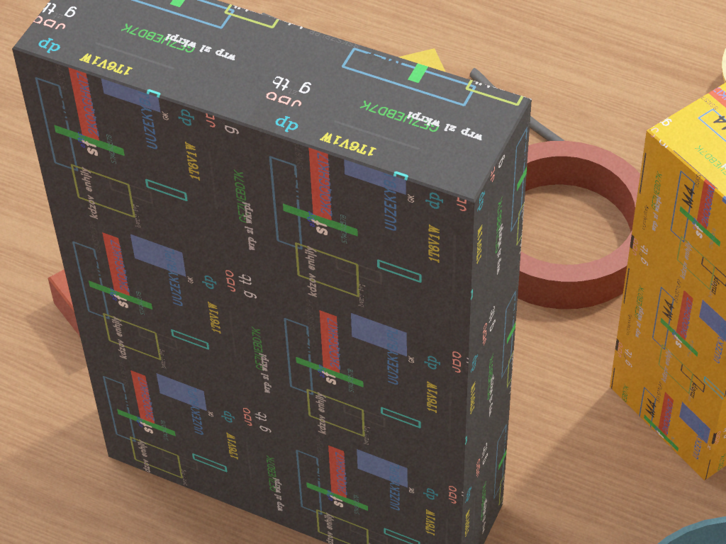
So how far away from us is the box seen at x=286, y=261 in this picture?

75.4 centimetres

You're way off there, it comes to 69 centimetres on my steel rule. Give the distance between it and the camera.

69 centimetres

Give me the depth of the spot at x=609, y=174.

95 centimetres

